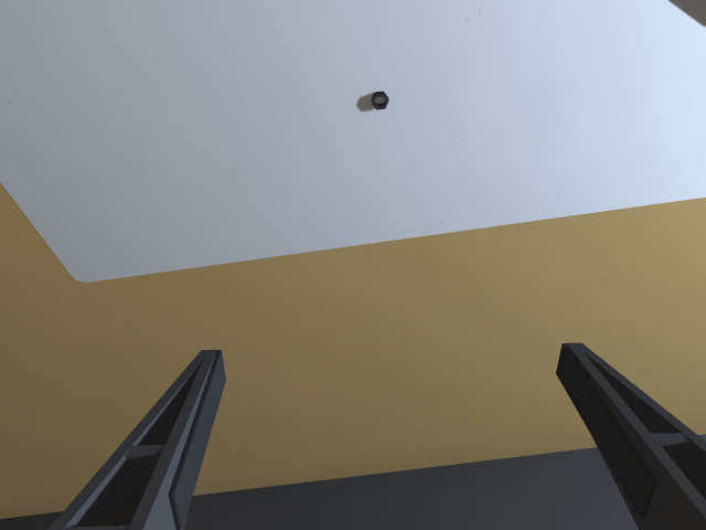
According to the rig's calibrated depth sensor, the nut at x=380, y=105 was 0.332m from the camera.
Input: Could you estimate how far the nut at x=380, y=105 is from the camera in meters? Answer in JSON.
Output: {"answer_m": 0.332}
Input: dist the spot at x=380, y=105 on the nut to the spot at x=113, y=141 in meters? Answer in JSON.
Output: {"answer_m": 0.176}
